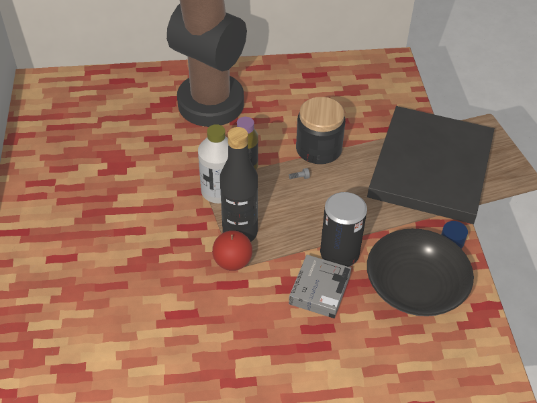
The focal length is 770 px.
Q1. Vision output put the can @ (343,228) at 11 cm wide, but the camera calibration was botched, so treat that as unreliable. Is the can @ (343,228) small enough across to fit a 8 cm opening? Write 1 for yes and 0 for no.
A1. 1

